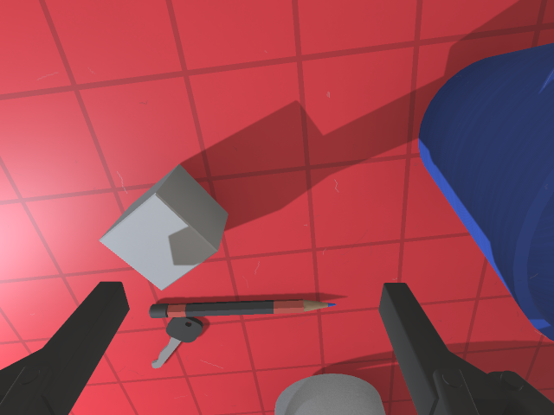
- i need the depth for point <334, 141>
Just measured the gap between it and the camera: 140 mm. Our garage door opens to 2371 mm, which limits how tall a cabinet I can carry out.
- The depth is 140 mm.
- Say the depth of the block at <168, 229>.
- The camera is 121 mm from the block at <168, 229>.
